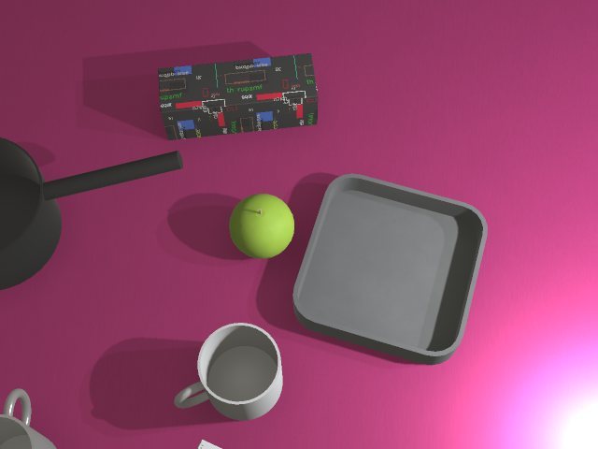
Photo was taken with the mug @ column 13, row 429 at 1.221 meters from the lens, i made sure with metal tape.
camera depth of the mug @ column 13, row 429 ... 1.221 meters
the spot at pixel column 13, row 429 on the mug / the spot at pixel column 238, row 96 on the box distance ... 0.628 meters
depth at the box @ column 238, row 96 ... 1.402 meters
